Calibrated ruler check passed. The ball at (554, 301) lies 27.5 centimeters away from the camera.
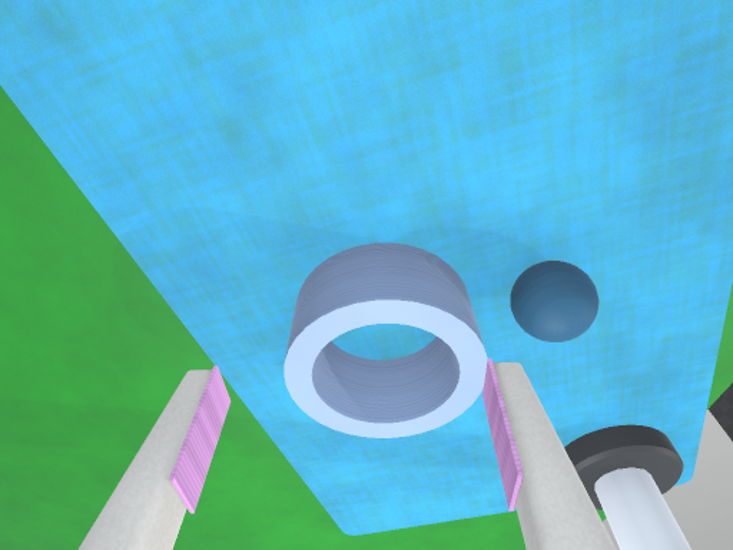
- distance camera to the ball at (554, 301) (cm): 27.5
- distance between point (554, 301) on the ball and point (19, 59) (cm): 33.2
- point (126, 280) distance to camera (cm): 32.4
